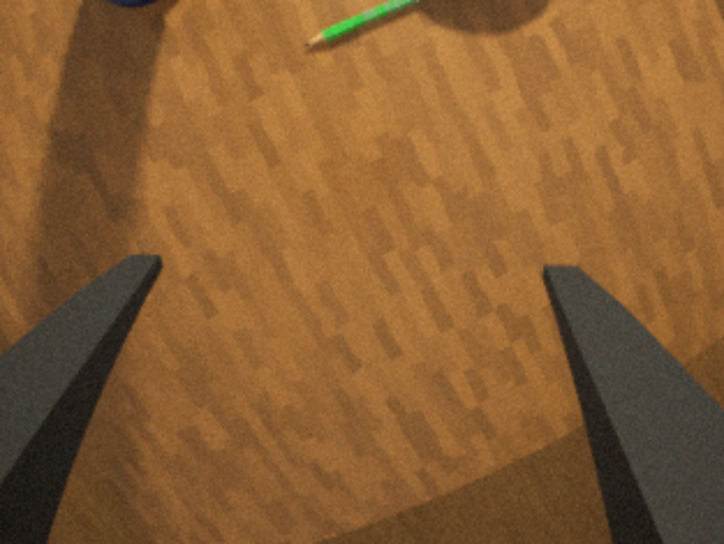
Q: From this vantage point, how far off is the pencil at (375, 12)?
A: around 323 mm
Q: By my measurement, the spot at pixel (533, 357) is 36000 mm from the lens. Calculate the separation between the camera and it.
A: About 400 mm, going by the photo. Is 36000 mm a typo?
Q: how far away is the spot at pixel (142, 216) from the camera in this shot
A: around 371 mm
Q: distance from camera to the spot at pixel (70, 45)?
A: around 335 mm
